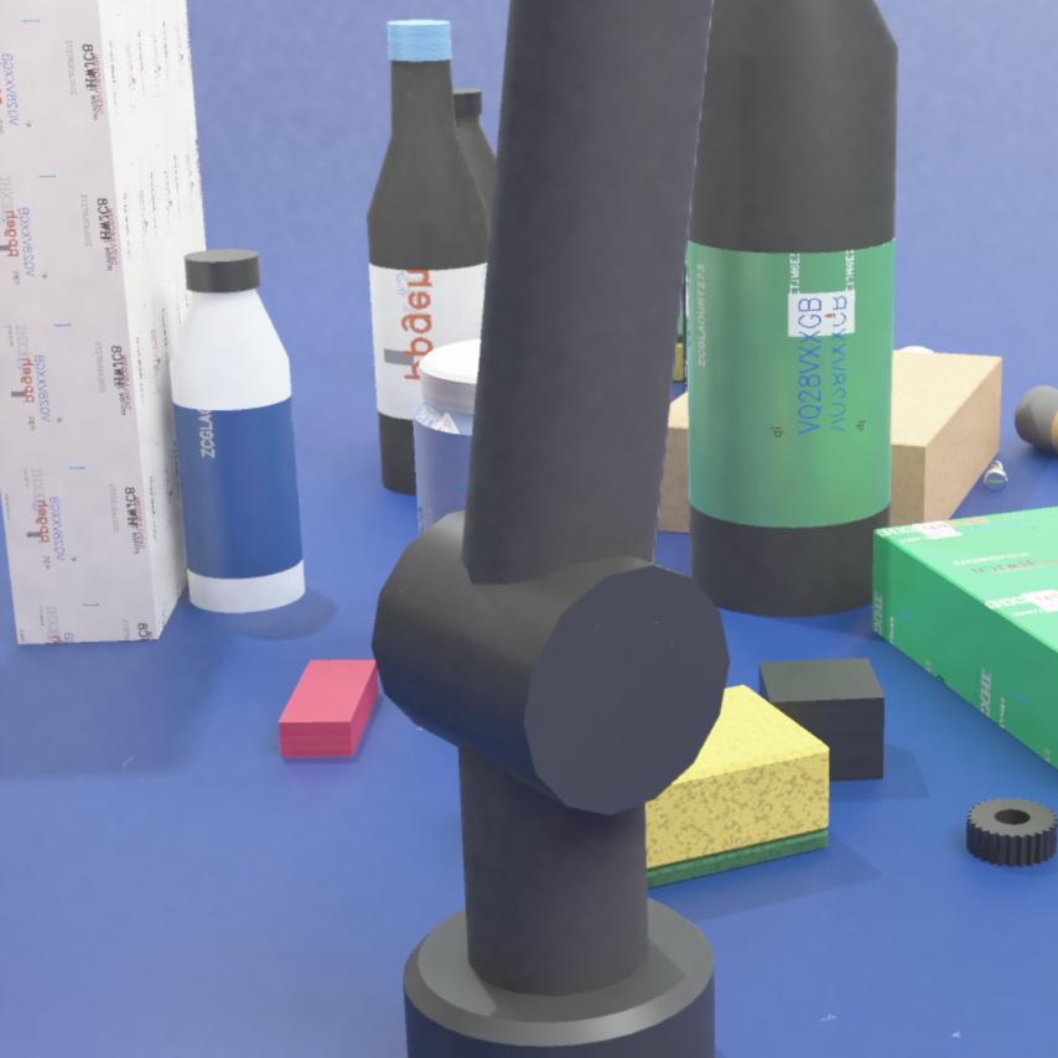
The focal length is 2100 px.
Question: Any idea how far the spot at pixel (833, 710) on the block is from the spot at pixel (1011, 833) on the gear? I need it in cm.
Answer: 8.5

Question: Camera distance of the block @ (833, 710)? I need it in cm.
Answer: 71.9

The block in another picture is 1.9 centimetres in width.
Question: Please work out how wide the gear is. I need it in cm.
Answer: 2.9

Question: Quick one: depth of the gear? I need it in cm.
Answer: 66.4

